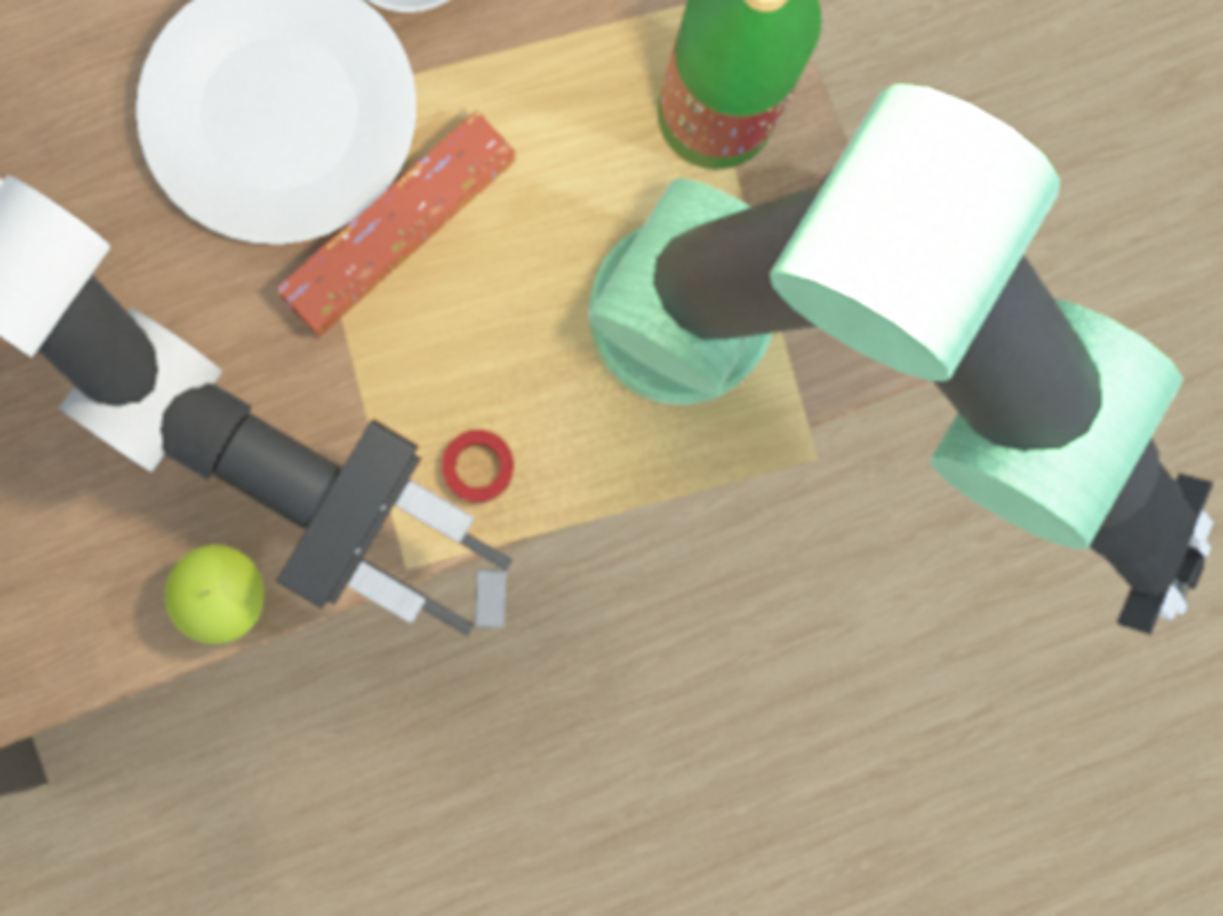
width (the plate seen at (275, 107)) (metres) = 0.2
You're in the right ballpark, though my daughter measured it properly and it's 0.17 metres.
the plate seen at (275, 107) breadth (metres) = 0.17
